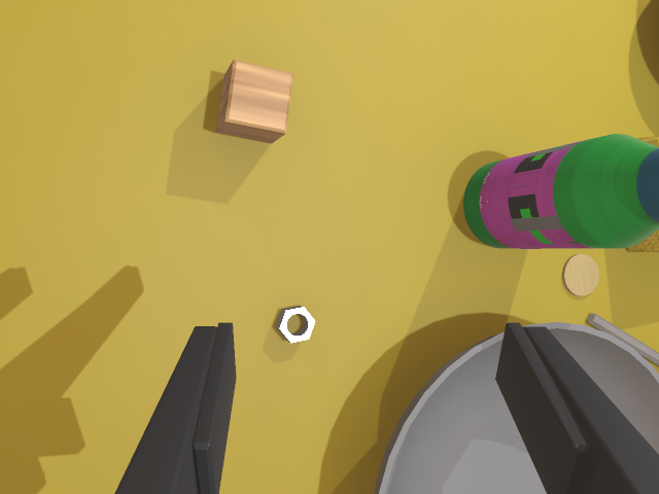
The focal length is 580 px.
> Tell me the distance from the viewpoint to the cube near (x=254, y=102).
~25.5 centimetres
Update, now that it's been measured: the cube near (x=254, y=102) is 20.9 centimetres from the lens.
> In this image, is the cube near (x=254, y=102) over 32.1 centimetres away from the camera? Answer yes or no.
no
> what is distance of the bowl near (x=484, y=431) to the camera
~26.4 centimetres
